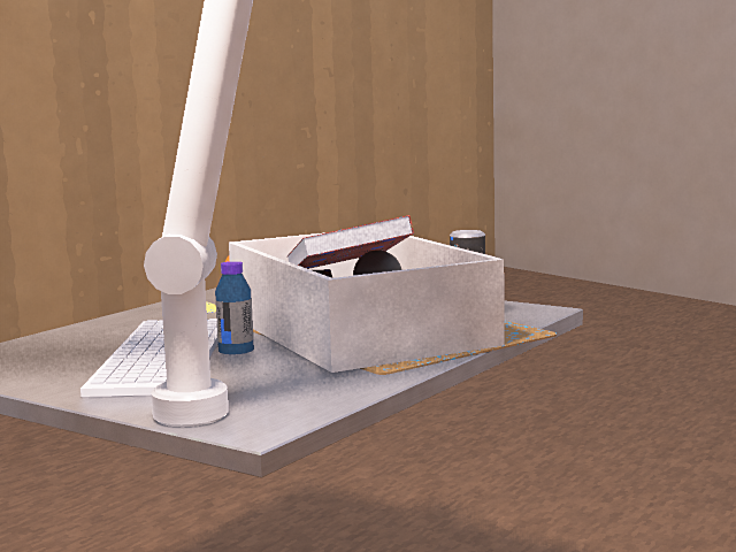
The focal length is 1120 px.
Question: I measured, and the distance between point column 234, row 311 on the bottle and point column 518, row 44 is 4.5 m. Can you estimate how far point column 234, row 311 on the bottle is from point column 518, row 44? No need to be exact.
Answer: 4.5 m

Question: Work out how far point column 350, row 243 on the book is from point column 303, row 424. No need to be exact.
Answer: around 0.4 m

